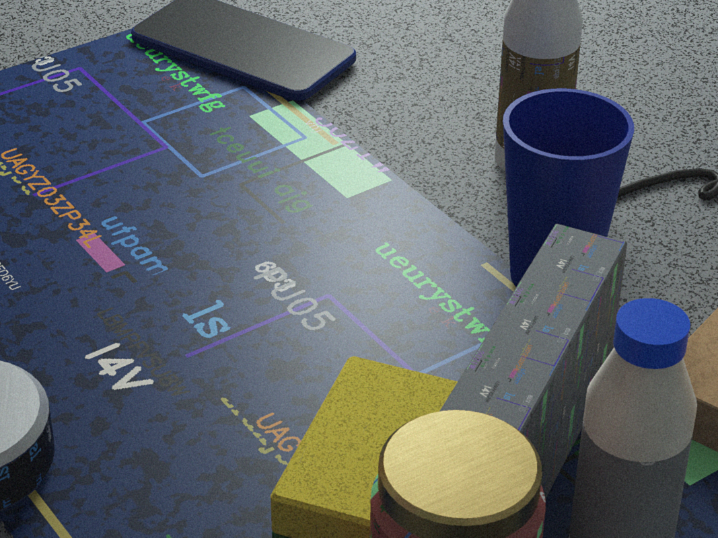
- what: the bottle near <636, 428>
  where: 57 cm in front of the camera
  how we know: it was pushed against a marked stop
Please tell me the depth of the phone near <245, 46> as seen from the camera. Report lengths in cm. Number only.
91.3

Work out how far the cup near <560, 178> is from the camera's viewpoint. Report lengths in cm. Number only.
70.4

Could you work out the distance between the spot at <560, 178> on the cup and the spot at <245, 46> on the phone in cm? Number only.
26.5

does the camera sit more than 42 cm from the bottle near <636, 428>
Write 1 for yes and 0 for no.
1

